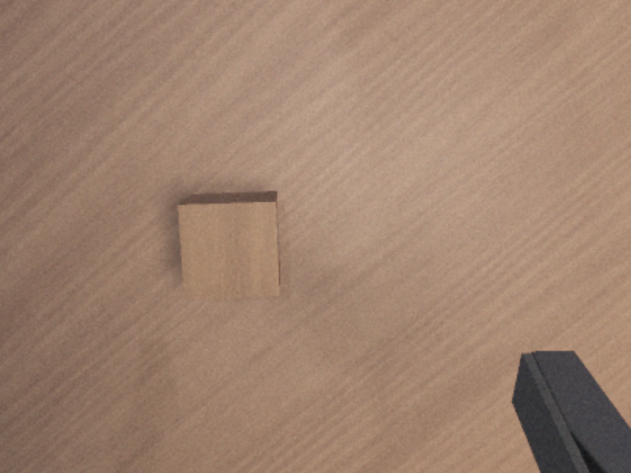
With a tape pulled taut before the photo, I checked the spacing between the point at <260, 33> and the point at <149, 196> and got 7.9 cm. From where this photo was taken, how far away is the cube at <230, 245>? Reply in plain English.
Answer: The camera is 23.1 cm from the cube at <230, 245>.
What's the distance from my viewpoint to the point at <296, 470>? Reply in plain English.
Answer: That's 28.6 cm.
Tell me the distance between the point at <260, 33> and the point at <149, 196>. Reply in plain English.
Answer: It's 7.9 cm.
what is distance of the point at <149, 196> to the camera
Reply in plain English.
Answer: The camera is 26.2 cm from the point at <149, 196>.
